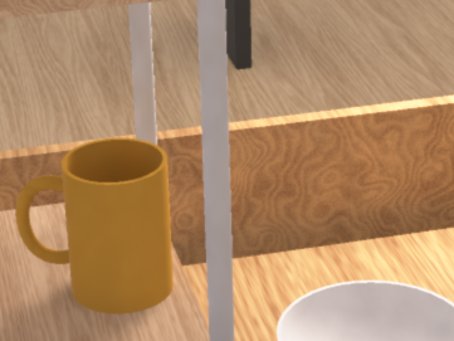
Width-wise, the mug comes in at 0.11 m.
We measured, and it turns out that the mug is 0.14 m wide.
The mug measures 0.14 m across.
